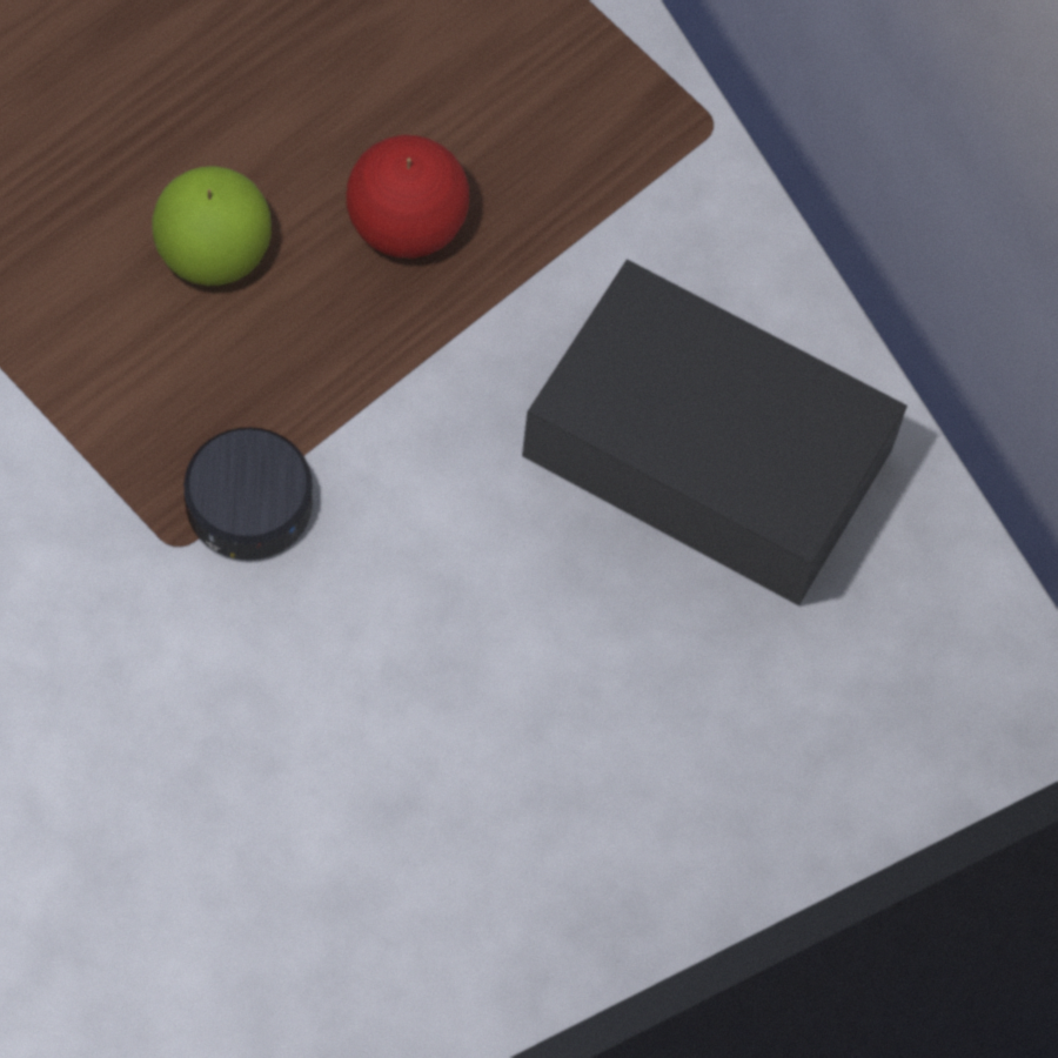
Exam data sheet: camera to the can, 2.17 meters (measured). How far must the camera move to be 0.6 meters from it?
Going by the figure you gave, it's 1.57 meters.
